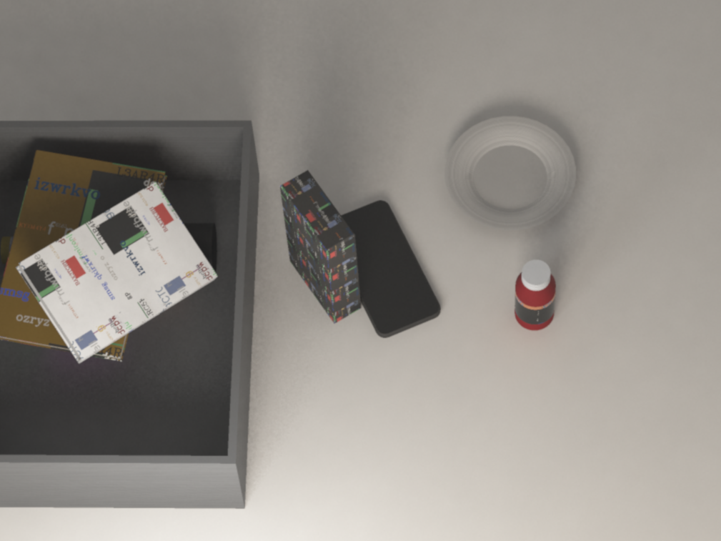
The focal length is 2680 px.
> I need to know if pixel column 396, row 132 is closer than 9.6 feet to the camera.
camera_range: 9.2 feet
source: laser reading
yep
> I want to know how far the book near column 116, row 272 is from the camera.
8.6 feet.
